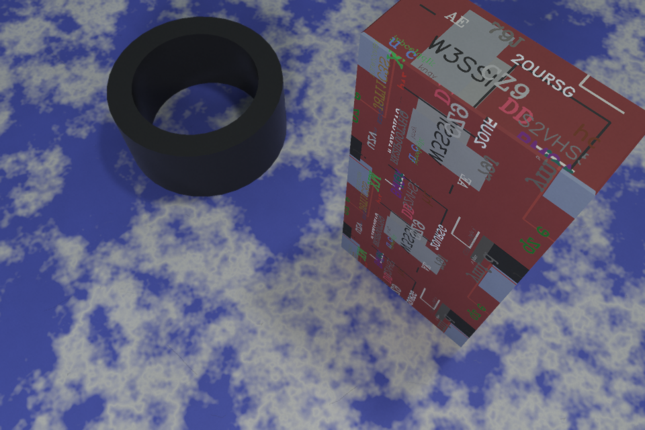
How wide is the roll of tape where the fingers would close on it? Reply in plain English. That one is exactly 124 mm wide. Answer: 124 mm
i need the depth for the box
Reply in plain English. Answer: That's 246 mm.
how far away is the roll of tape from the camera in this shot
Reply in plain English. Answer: The depth is 482 mm.
